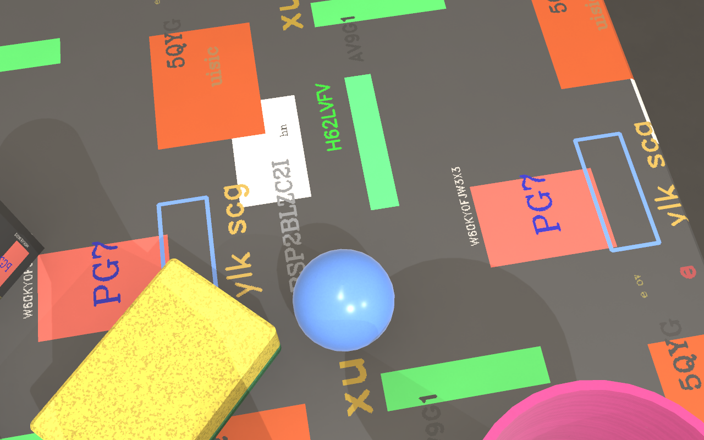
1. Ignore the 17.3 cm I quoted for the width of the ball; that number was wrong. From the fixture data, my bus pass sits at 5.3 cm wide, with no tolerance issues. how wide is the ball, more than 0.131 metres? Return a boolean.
false
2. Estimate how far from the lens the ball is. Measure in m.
Somewhere near 0.312 metres.
